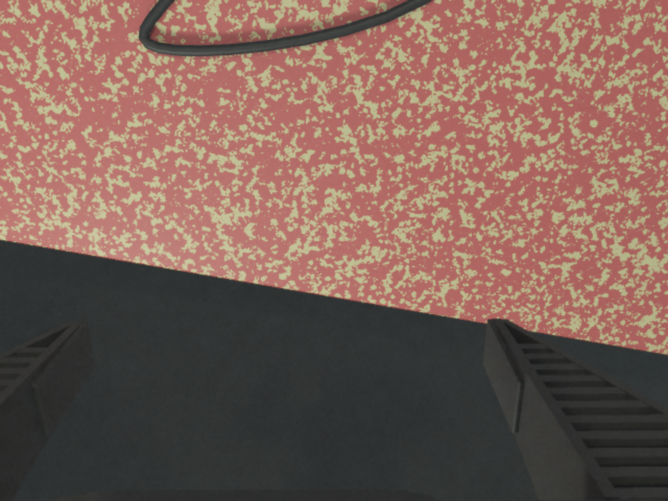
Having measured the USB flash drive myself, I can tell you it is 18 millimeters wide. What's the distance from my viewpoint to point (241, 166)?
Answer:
372 millimeters.
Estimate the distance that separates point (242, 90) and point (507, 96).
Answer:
158 millimeters.
